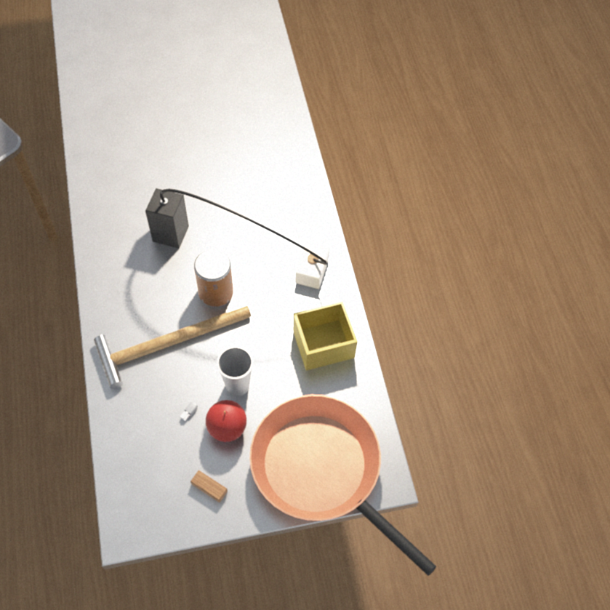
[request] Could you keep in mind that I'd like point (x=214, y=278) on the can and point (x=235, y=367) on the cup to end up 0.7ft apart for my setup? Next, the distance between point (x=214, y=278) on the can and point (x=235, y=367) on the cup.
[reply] 0.6ft
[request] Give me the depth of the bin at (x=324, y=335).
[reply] 5.5ft
